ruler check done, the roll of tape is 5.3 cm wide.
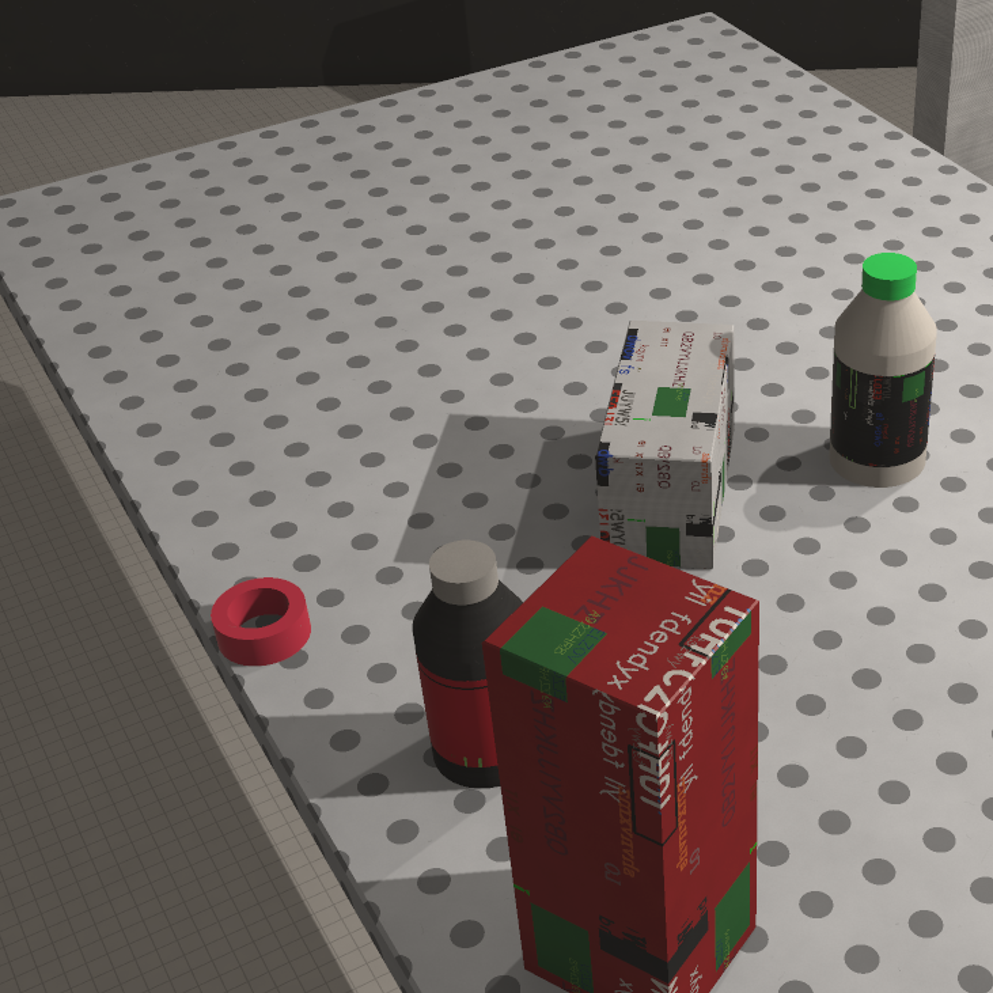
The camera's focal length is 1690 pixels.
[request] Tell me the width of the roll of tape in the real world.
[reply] 5.3 cm
